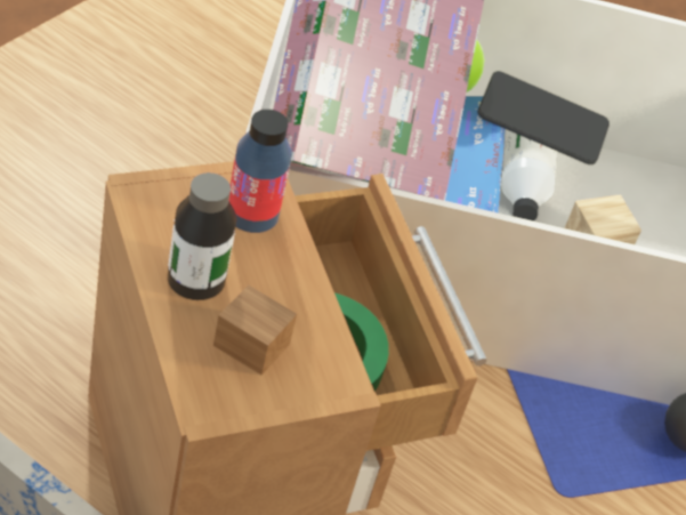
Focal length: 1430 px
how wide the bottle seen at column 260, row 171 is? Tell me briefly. 1.7 inches, roughly.
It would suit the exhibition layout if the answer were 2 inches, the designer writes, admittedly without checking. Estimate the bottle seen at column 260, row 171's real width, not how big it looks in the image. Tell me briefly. 1.7 inches or so.
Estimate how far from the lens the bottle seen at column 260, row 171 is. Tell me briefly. The depth is 45.6 inches.
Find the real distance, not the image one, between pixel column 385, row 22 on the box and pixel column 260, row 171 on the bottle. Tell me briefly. 12 inches or so.
